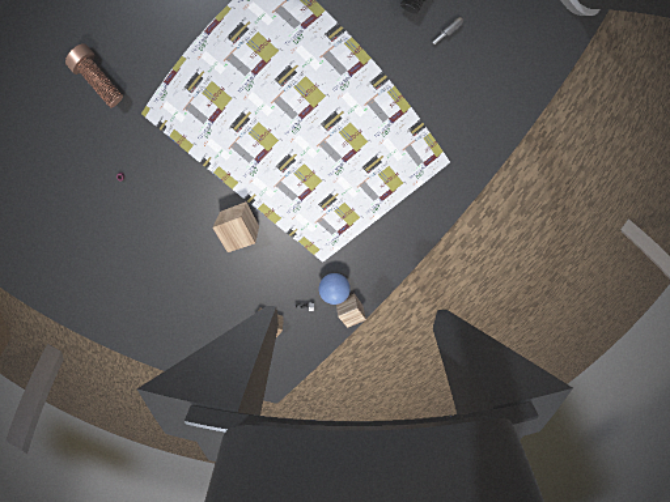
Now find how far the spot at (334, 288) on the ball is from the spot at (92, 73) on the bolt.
391 mm
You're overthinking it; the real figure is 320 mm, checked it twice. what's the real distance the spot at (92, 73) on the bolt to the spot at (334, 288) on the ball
320 mm
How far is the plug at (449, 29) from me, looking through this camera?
185 mm
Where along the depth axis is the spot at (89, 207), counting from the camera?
251 mm
